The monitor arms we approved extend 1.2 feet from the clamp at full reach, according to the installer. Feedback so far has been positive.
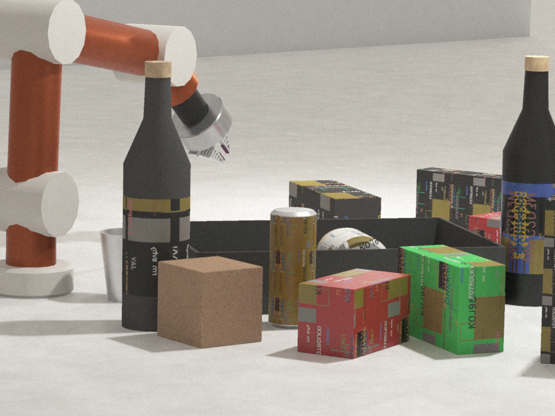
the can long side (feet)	0.5
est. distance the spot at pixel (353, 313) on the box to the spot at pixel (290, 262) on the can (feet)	0.6
